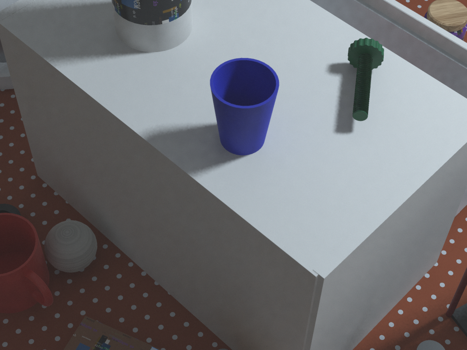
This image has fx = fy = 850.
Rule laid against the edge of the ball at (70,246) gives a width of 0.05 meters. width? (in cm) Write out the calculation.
Actual size = 5.0 cm, as given
Answer: 5.0 cm
